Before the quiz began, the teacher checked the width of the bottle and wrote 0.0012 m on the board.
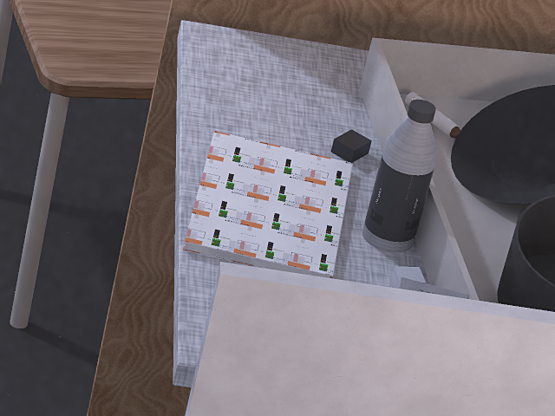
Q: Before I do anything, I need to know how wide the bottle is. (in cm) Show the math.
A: 0.0012 m can't be right, so I'll go by the picture.
Depth ≈ 302.1 cm
Edges: (378, 168), (429, 182)
Apparent size = √((429 - 378)² + (182 - 168)²) = 53 px
Focal length ≈ 2680 px
True size = depth · apparent size / focal length = 302.1 · 53 / 2680 = 6.0 cm
